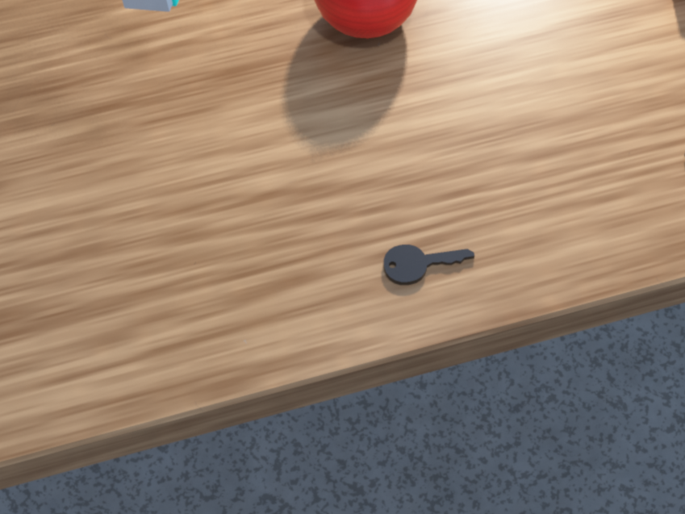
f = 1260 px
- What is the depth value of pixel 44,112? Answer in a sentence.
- Pixel 44,112 has a depth from the camera of 28.3 inches.
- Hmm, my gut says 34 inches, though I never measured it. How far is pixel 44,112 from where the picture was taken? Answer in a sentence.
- Along the camera's viewing axis, pixel 44,112 is 28.3 inches out.
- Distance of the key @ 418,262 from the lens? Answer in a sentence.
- The distance from the camera to the key @ 418,262 is 26 inches.
